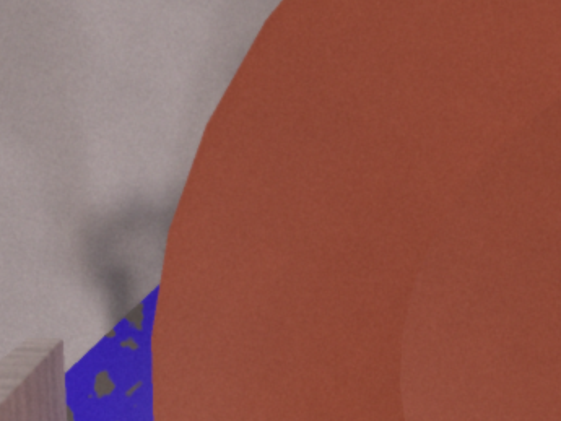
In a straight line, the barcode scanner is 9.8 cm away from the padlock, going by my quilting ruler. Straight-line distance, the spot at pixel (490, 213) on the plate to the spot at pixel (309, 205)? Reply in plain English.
Straight-line distance, the spot at pixel (490, 213) on the plate to the spot at pixel (309, 205): 4.1 cm.

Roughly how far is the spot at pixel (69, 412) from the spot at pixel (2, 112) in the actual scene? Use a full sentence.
The straight-line distance between the spot at pixel (69, 412) and the spot at pixel (2, 112) is 7.2 cm.

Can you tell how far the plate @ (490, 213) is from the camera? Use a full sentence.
Seen from the camera, the plate @ (490, 213) lies at a depth of 13.1 cm.

